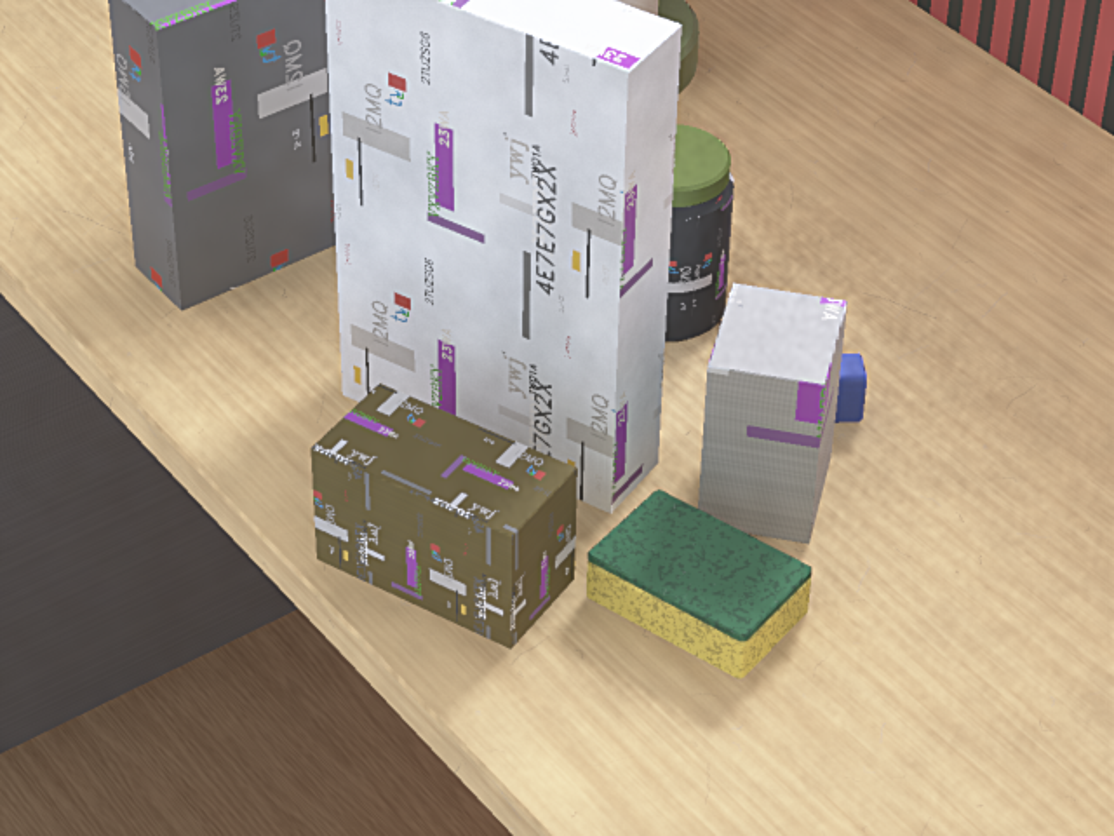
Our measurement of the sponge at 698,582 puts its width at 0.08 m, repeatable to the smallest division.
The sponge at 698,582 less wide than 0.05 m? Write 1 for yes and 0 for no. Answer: 0
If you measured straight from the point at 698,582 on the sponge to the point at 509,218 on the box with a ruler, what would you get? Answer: roughly 0.24 m
